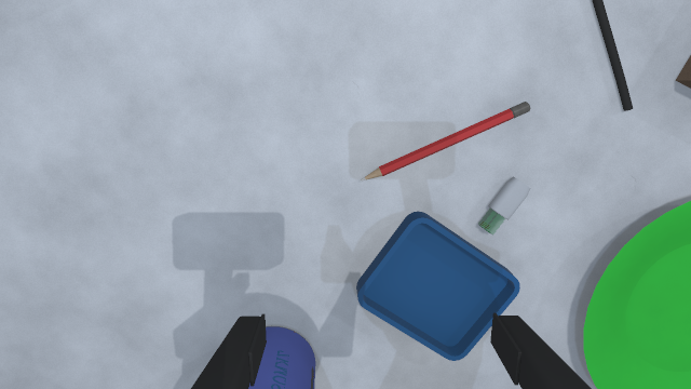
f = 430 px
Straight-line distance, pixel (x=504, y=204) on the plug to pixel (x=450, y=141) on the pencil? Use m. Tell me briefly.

approx 0.061 m

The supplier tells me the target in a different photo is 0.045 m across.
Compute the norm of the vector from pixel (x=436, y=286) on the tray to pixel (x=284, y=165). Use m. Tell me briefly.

Somewhere around 0.147 m.

